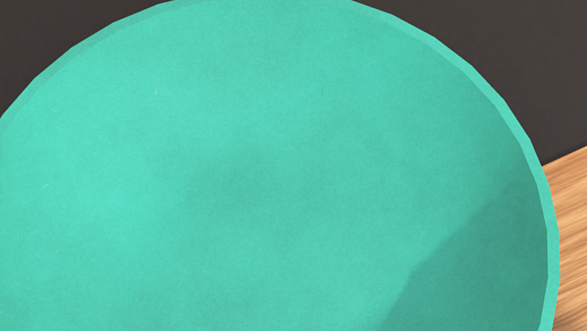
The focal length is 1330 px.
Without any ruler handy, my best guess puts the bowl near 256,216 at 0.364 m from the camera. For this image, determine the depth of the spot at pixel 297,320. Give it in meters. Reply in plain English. The depth is 0.354 m.
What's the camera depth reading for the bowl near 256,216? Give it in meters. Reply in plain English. Estimated at 0.368 m.
